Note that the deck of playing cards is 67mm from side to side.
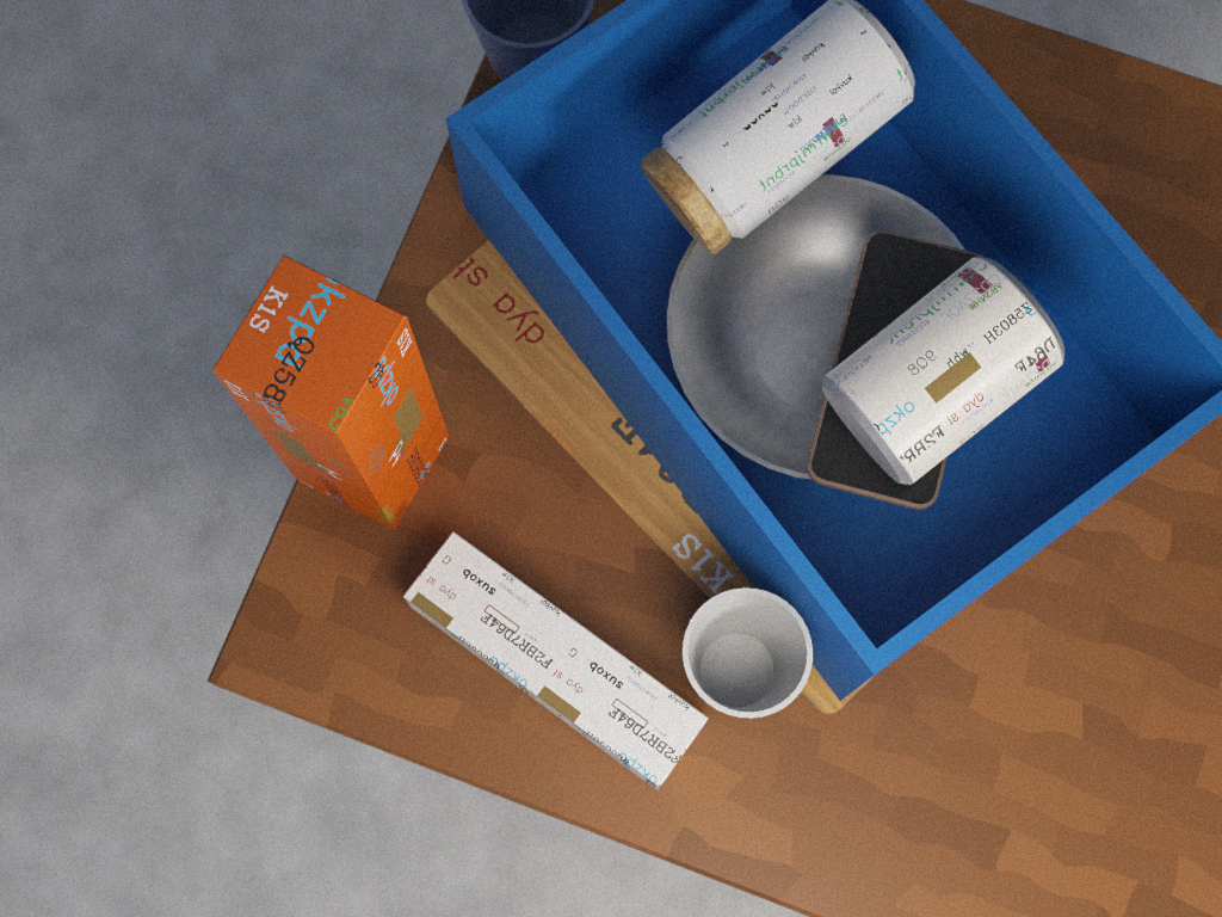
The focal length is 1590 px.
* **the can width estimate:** 72mm
